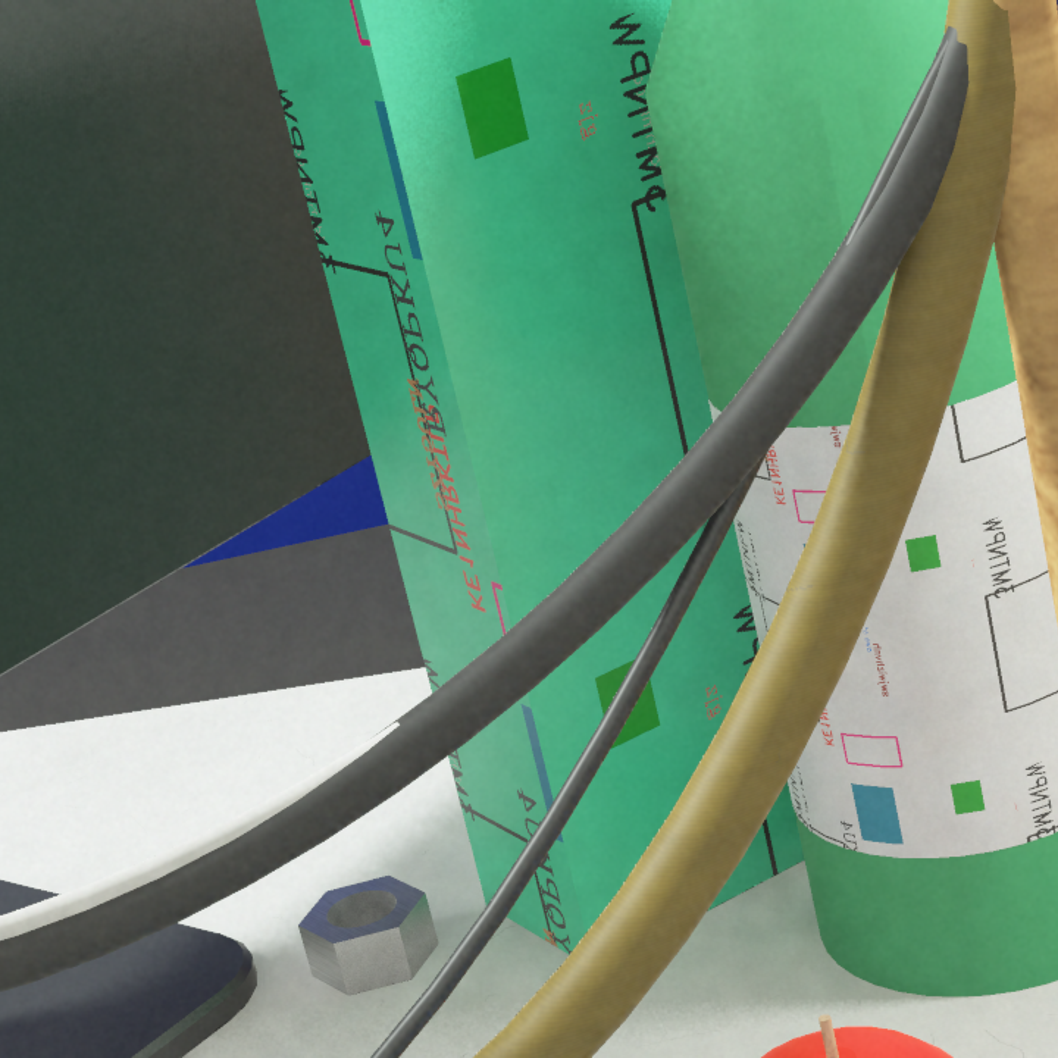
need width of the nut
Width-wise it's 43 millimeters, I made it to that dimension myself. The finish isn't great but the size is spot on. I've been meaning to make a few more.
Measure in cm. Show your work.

Physical size ≈ 4.3 cm (as stated)
There's nothing to calculate: the width is 4.3 cm.
